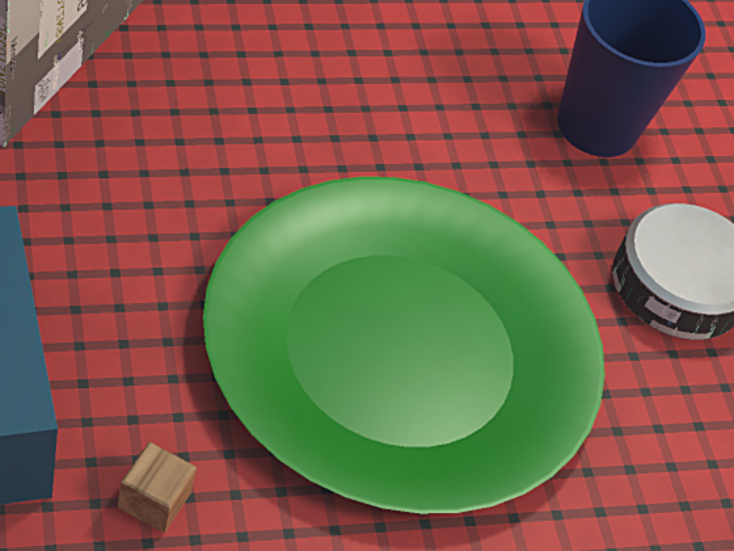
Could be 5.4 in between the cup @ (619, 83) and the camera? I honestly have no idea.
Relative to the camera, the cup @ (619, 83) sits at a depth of 40.4 in.
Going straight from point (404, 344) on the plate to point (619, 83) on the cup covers 8.6 in.
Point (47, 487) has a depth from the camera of 33.6 in.
